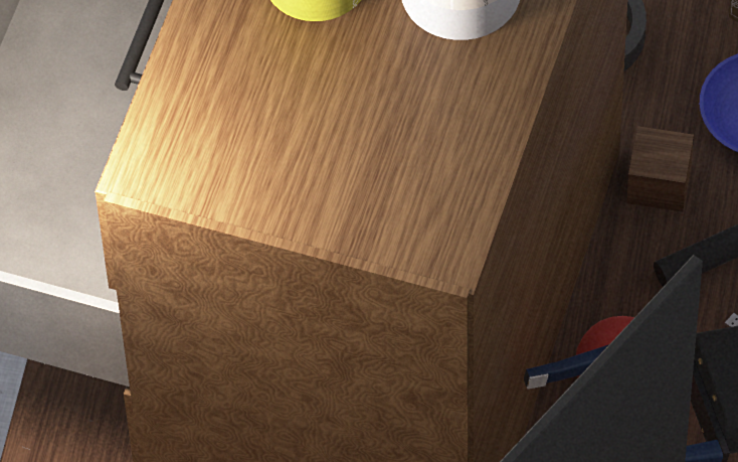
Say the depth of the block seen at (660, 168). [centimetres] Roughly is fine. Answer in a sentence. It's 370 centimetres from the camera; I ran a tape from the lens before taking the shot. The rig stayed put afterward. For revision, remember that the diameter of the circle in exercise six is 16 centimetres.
In camera coordinates, the block seen at (660, 168) has a depth of 370 centimetres.

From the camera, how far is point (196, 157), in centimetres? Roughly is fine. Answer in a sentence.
Along the camera's viewing axis, point (196, 157) is 323 centimetres out.

